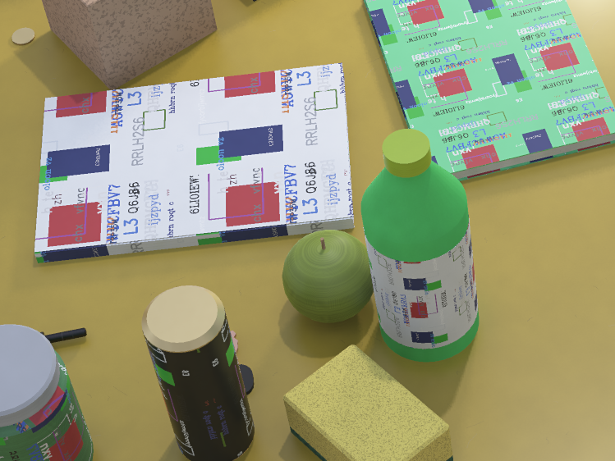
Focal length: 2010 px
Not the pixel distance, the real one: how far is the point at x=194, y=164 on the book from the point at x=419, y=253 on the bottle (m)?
about 0.28 m

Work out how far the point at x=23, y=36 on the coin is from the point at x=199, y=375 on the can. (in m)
about 0.48 m

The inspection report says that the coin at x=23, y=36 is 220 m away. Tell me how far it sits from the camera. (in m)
Roughly 1.64 m. The 220 m figure must have the wrong number or unit.

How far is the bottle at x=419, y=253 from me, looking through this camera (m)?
about 1.29 m

